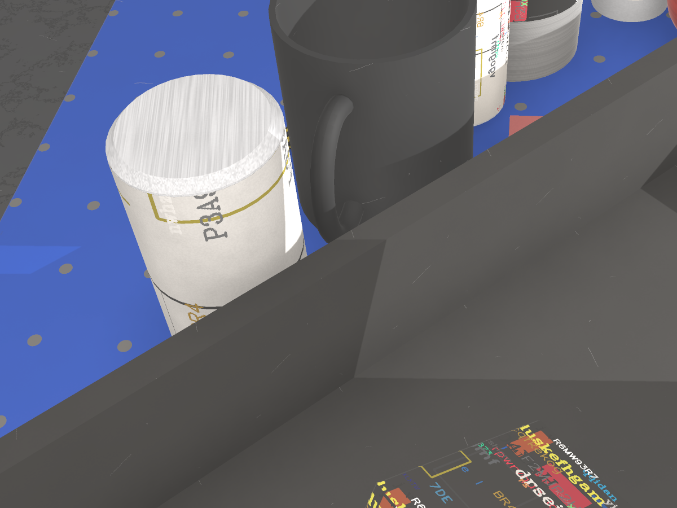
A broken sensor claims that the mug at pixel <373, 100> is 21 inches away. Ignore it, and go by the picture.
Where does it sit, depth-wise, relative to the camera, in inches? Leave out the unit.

15

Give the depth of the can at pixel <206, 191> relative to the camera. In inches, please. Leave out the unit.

13

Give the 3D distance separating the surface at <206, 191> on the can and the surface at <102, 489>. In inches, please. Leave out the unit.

5

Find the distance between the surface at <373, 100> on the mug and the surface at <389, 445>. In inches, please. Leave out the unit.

6

